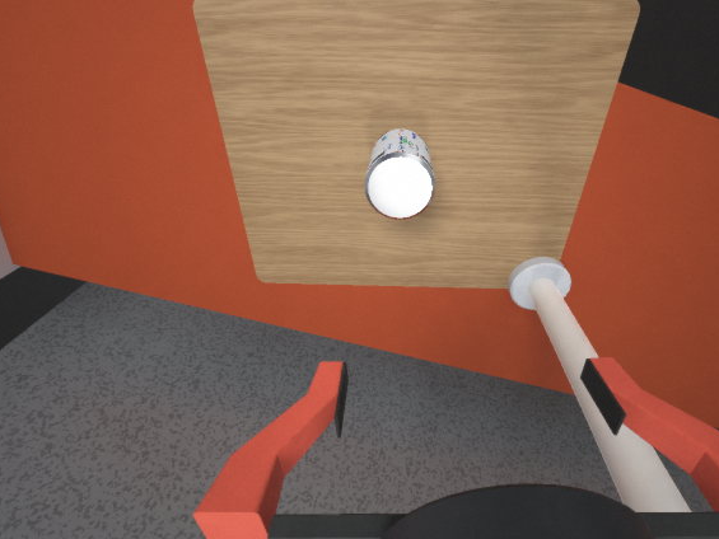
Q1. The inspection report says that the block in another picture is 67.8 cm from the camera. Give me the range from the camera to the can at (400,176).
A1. Approximately 35.4 cm.

